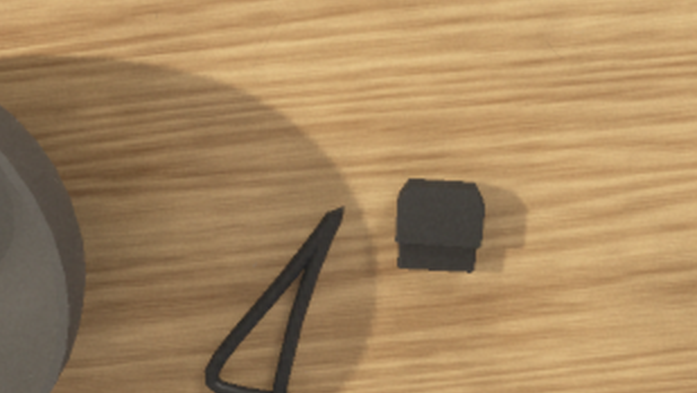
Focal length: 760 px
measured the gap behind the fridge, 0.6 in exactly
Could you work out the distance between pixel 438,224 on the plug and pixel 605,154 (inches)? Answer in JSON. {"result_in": 2.4}
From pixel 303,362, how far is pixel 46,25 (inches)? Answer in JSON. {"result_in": 5.8}
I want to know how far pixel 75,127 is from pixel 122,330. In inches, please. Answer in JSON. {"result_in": 3.1}
